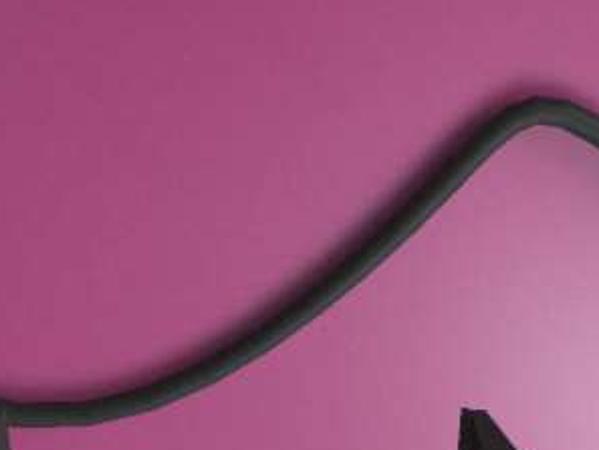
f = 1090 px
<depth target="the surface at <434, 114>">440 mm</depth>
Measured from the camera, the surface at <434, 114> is 440 mm away.
